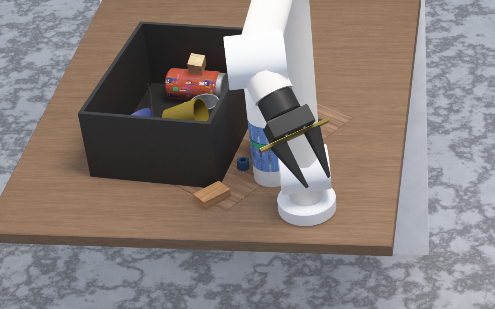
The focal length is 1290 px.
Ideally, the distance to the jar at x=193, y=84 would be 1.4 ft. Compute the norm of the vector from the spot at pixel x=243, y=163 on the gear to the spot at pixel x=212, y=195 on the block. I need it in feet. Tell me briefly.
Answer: About 0.4 ft, straight-line.
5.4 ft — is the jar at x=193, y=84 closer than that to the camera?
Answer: nope
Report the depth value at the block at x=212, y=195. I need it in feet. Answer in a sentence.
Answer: I'd estimate 9 ft.
